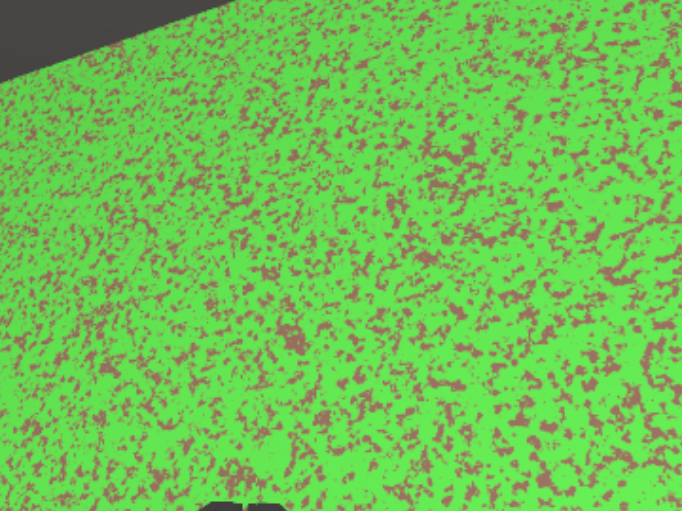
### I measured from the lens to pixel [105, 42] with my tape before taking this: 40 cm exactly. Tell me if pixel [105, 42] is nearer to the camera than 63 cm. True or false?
True.

